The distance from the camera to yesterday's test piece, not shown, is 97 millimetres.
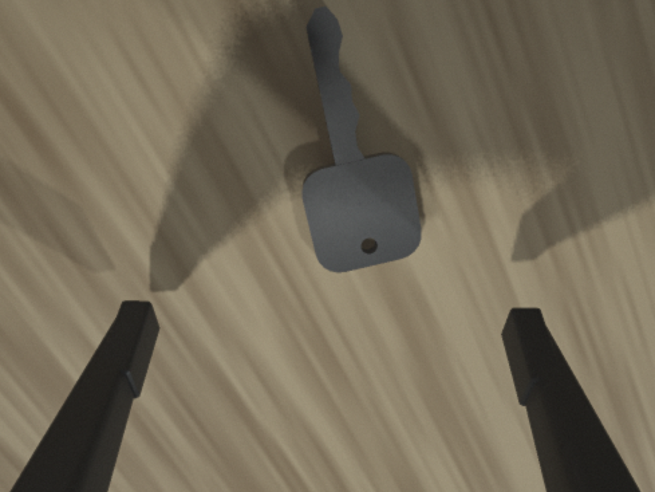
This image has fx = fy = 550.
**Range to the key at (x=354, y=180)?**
About 124 millimetres.

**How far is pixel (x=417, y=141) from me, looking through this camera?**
About 126 millimetres.

